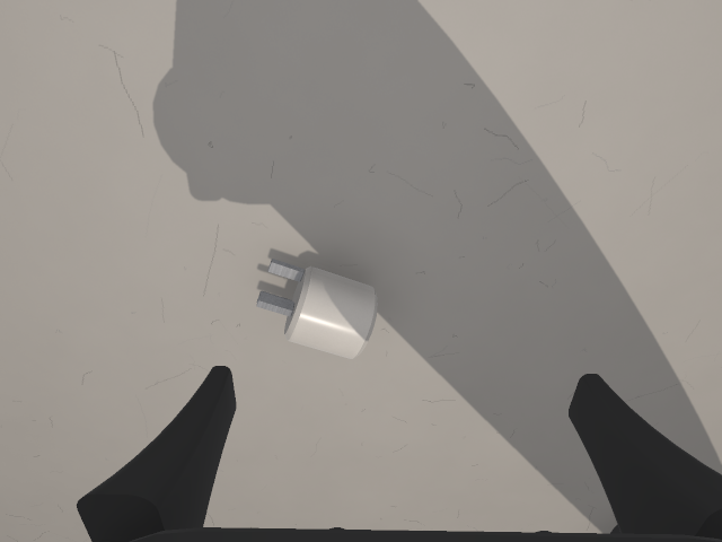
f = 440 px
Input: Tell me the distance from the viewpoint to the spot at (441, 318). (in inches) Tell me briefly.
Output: Estimated at 10.6 in.
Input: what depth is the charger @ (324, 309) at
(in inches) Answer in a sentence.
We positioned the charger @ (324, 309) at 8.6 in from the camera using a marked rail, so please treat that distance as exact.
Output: No need to estimate: it's 8.6 in.
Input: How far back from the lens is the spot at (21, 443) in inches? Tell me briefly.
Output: 12.5 in from the camera.
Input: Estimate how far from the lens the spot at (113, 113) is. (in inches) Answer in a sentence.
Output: It's 8 in away.
